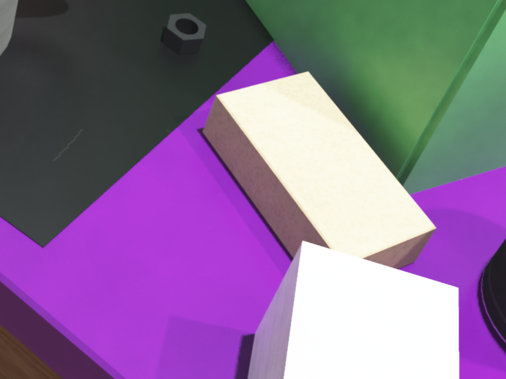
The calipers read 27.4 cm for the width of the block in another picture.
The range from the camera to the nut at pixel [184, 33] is 55 cm.
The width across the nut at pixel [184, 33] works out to 1.9 cm.
